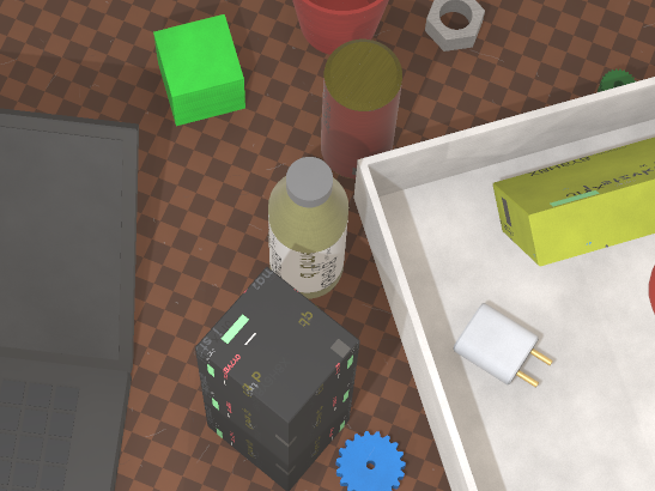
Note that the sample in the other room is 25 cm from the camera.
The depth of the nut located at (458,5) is 141.3 cm.
